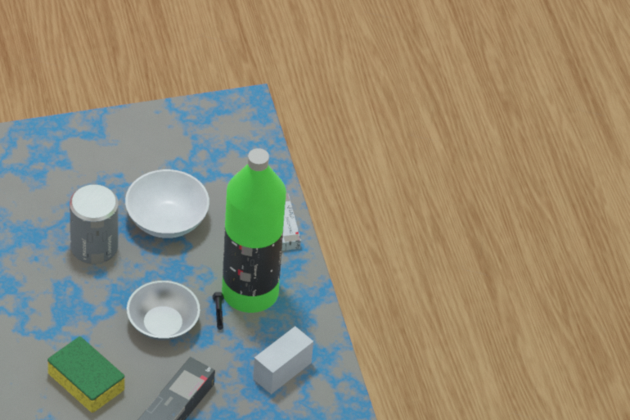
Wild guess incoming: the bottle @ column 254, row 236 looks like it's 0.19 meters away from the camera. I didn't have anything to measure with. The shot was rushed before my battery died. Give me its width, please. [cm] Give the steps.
Depth ≈ 400.3 cm
Edge pixels: (225, 228), (282, 232)
Apparent size = √((282 - 225)² + (232 - 228)²) = 57 px
Focal length ≈ 2690 px
Actual size = depth × apparent size / focal length = 400.3 × 57 / 2690 = 8.5 cm
